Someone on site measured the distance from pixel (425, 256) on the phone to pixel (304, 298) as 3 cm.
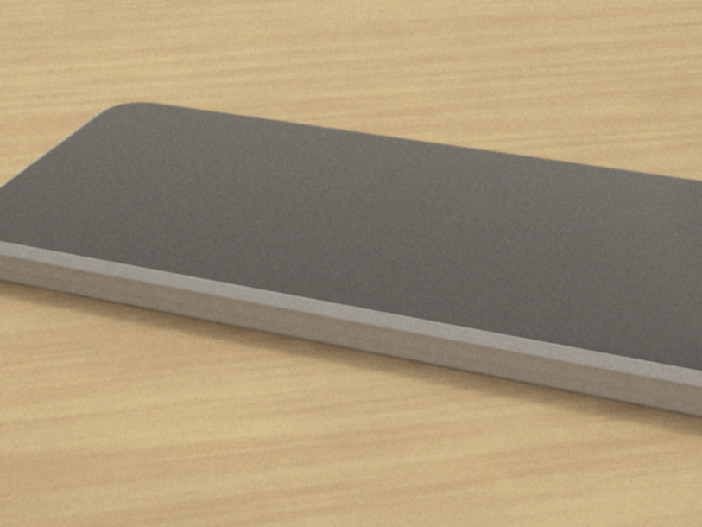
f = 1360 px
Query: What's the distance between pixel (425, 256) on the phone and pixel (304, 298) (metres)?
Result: 0.03 m
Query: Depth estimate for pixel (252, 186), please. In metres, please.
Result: 0.307 m
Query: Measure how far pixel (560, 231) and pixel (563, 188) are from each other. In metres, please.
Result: 0.022 m
